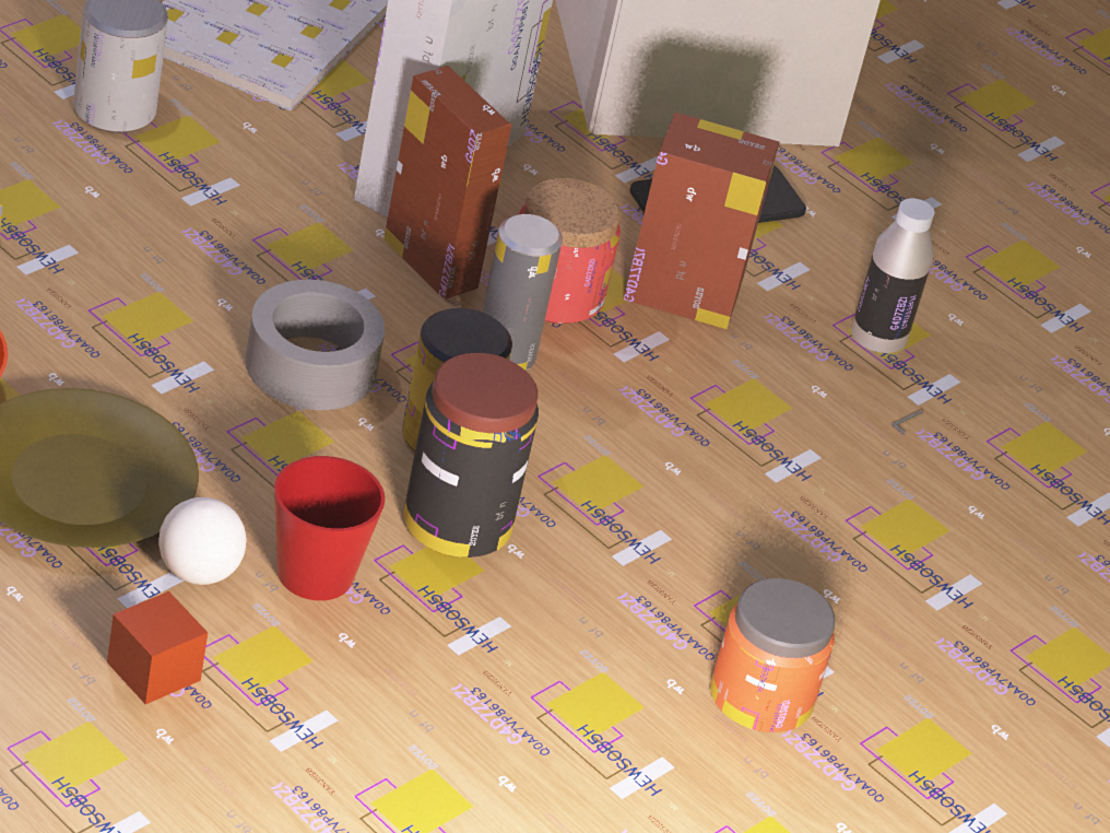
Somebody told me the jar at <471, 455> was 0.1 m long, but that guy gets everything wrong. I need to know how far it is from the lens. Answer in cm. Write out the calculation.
Actual size ≈ 16.1 cm
Endpoints: (448, 554), (493, 356)
Apparent size = √((493 - 448)² + (554 - 356)²) = 203 px
Focal length ≈ 3570 px
Distance from the camera = focal length × actual size / apparent size = 3570 × 16.1 / 203 = 283.1 cm
